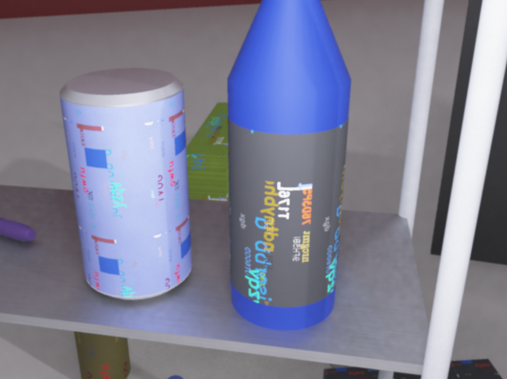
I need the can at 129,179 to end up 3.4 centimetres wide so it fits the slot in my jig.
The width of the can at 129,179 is 6.2 centimetres.
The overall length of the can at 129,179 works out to 13.1 centimetres.
